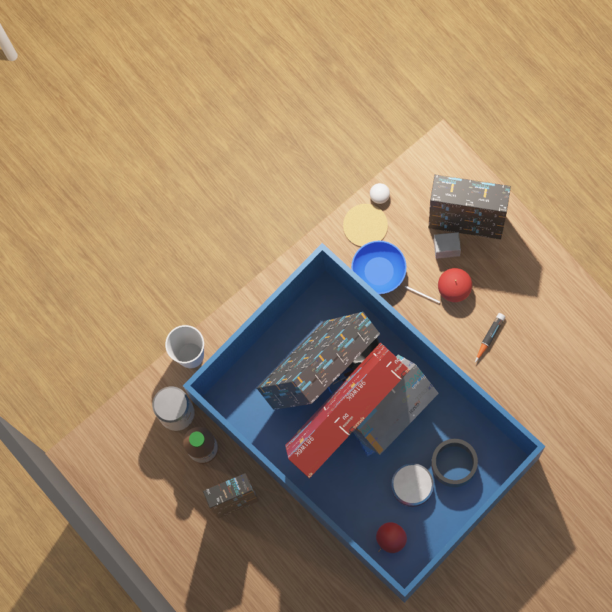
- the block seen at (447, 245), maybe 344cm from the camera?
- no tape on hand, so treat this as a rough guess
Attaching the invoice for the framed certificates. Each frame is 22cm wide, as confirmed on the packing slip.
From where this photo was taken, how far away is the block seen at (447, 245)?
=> 380cm
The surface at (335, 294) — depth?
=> 384cm
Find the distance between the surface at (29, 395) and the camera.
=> 450cm
